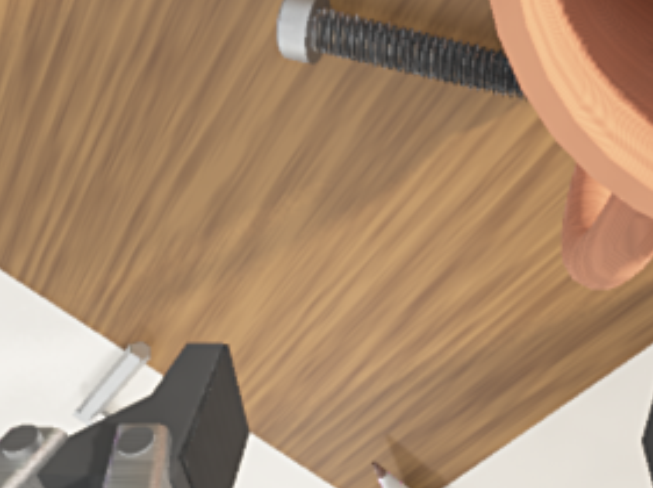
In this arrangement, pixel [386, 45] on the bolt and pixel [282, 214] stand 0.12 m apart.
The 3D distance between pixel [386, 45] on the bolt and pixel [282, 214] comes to 0.12 m.
